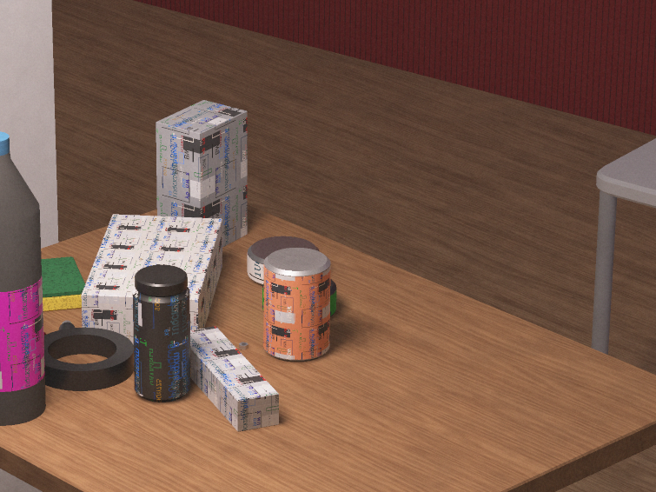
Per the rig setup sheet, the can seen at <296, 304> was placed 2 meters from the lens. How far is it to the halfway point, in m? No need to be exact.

1 meter

